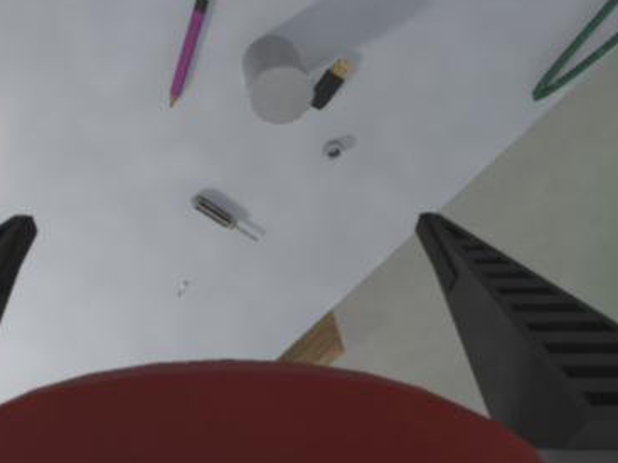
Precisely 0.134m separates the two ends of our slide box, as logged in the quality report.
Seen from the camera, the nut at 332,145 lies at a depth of 0.41m.
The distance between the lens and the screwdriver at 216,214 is 0.432m.
